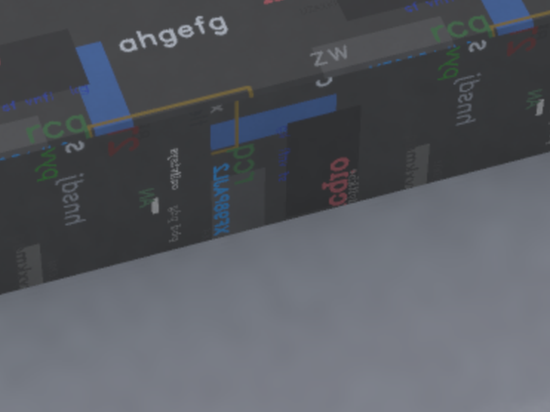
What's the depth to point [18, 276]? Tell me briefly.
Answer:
Depth: 45.9 centimeters.
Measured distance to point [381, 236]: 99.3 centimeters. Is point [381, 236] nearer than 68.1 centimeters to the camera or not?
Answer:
No
